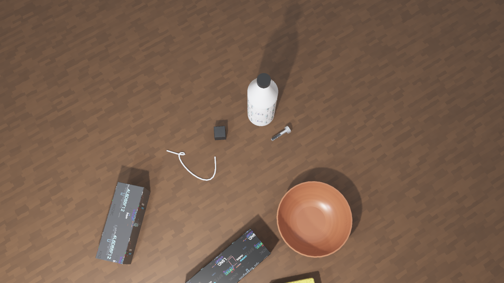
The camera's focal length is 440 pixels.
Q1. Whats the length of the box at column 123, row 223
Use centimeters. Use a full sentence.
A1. The true length of the box at column 123, row 223, not its pixel size, is 17.5 centimeters.

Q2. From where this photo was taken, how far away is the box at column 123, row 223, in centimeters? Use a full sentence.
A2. The box at column 123, row 223 has a depth from the camera of 100.5 centimeters.

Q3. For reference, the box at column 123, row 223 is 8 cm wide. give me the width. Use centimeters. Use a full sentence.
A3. Width-wise, the box at column 123, row 223 comes in at 8 centimeters.

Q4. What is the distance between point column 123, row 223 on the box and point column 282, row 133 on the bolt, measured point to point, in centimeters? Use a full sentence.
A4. The 3D distance between point column 123, row 223 on the box and point column 282, row 133 on the bolt comes to 44.2 centimeters.

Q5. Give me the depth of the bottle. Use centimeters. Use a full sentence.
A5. The distance from the camera to the bottle is 99.1 centimeters.

